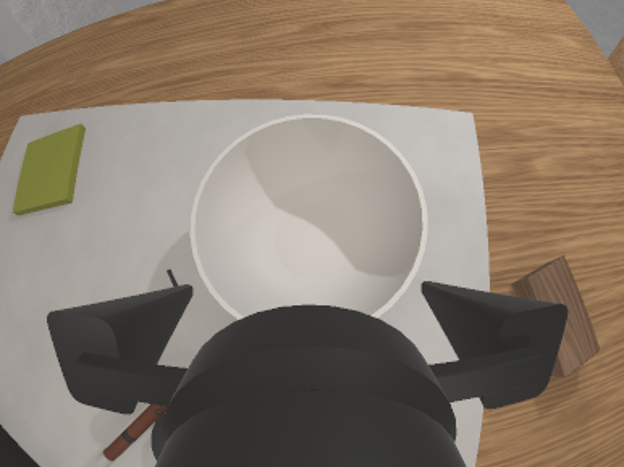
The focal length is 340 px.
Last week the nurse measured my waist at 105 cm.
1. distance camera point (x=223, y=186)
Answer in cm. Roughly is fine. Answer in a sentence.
Its depth is about 21 cm.
